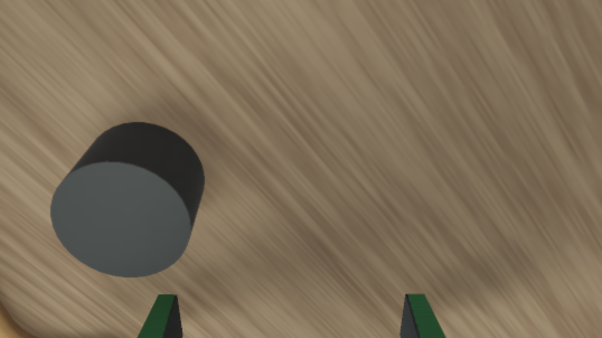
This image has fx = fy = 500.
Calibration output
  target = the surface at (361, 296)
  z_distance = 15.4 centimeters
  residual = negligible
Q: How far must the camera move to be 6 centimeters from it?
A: 9.4 centimeters
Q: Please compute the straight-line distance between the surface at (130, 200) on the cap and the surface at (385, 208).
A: About 6.8 centimeters
